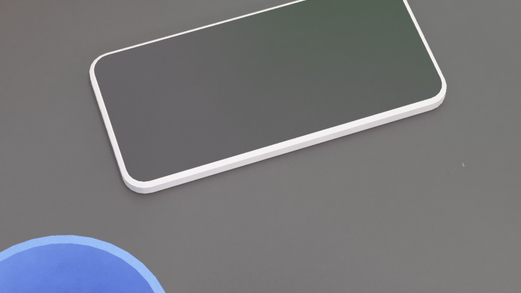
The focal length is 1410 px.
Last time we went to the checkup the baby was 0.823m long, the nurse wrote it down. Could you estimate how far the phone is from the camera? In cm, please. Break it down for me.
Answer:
Actual span ≈ 14.6 cm
Edge pixels: (106, 129), (423, 35)
Span in pixels = √((423 − 106)² + (129 − 35)²) = 331 px
Distance from the camera = focal length × actual span / span in pixels = 1410 × 14.6 / 331 = 62.2 cm
